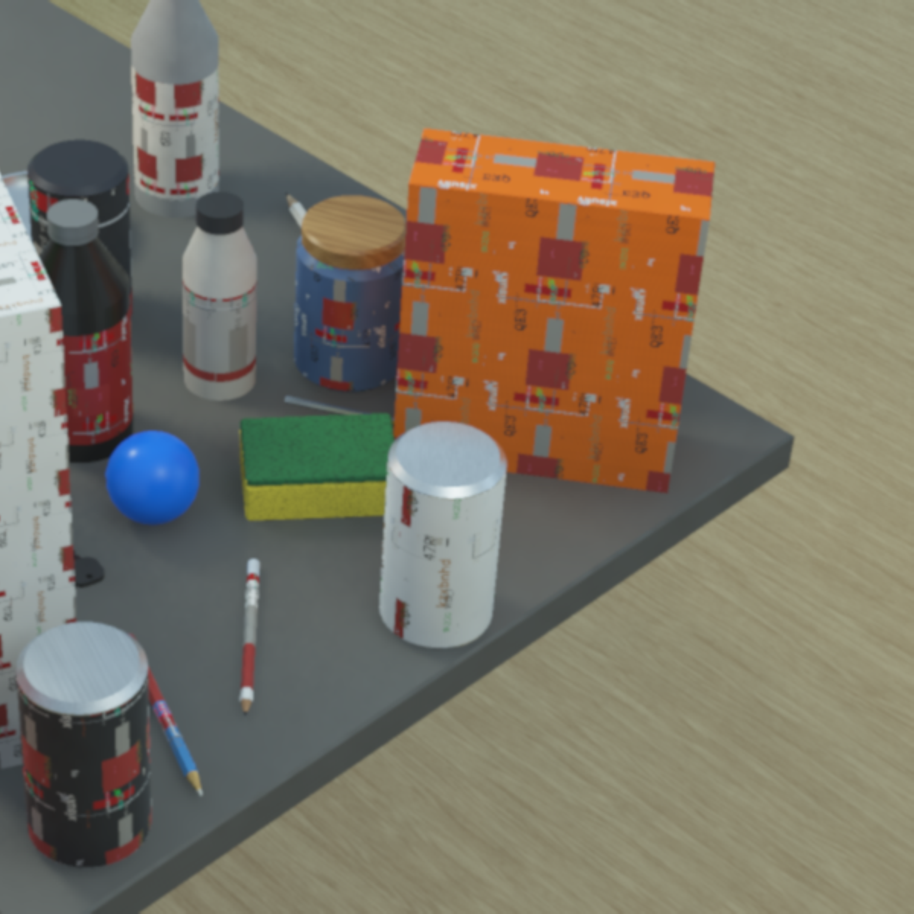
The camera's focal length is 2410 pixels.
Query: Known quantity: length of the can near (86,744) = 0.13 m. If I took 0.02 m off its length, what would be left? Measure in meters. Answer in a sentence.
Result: That would be 0.11 m.
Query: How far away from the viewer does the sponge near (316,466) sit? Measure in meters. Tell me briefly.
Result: 1.45 m.
